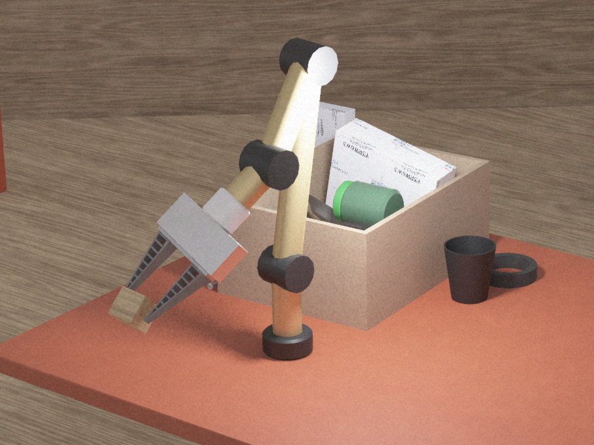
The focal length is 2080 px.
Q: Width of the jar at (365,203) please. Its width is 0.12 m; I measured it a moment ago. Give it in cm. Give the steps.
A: Actual size ≈ 12.0 cm (as stated)
So the width is 12.0 cm.
